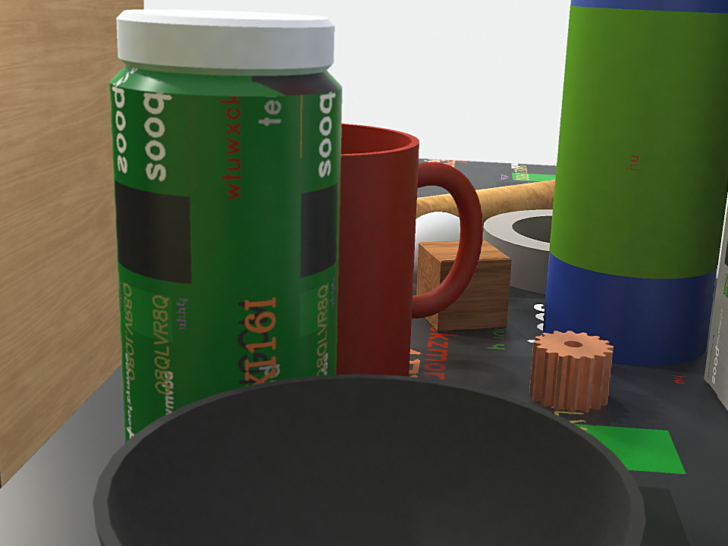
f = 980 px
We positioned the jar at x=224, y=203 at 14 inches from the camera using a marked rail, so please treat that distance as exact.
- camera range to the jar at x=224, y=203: 14 inches
